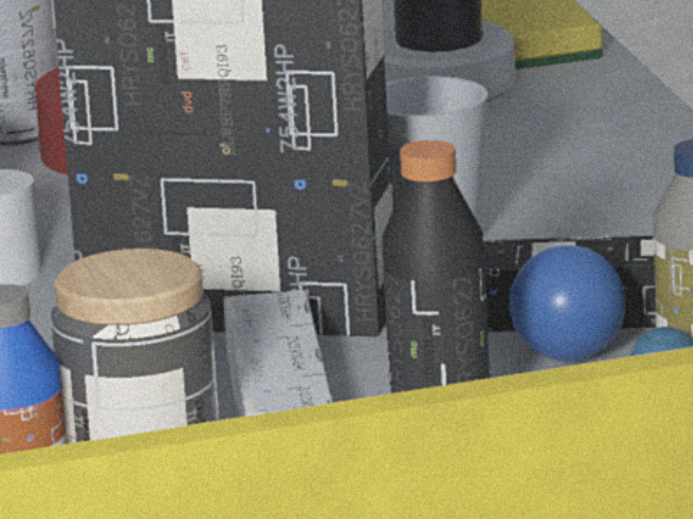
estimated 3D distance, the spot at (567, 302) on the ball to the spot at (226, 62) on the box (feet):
0.8
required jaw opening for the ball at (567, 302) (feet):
0.2
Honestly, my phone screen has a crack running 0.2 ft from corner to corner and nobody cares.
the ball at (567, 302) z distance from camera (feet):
8.2
